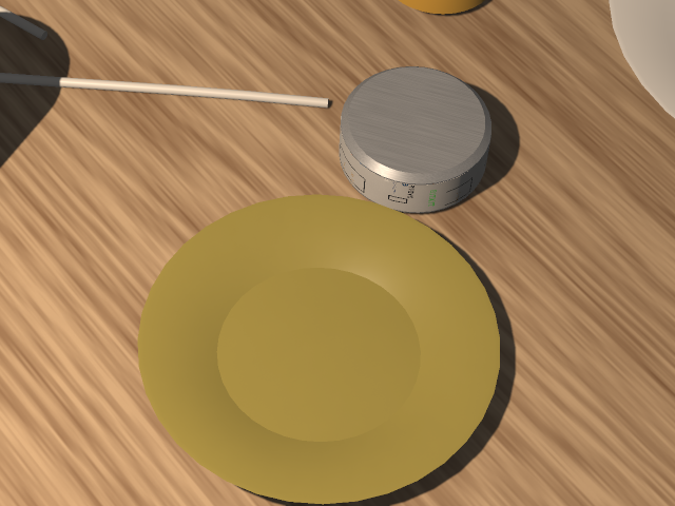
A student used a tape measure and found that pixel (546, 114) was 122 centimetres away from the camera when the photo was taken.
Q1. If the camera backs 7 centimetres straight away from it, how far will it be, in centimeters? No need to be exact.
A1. 129 centimetres

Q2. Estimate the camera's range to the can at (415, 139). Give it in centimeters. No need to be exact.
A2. 115 centimetres

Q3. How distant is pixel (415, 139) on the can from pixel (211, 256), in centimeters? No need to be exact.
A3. 16 centimetres

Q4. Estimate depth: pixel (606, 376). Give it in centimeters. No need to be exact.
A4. 109 centimetres

